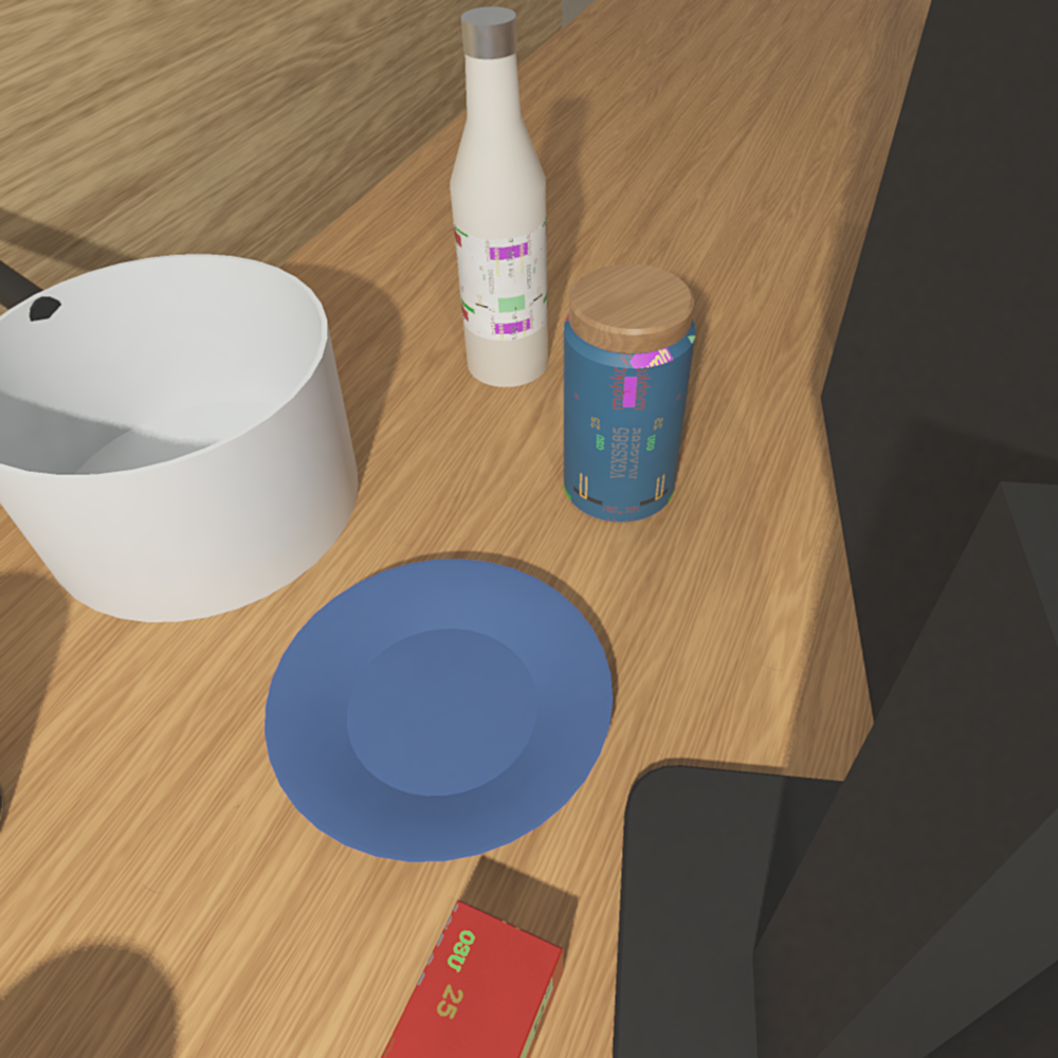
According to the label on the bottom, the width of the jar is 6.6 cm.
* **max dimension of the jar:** 14.7 cm
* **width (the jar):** 6.6 cm
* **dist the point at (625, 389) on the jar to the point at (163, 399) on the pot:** 33.7 cm
